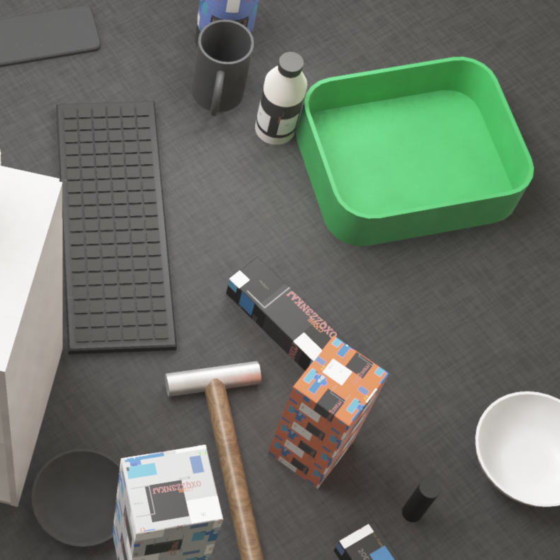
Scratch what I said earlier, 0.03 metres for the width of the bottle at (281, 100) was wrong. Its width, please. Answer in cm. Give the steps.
Depth: about 167.4 cm
Endpoints: (262, 92), (302, 103)
Size in pixels = sqrt((302 - 262)^2 + (103 - 92)^2) = 41 px
Focal length: about 1340 px
Real size = depth * size in pixels / focal length = 167.4 * 41 / 1340 = 5.1 cm
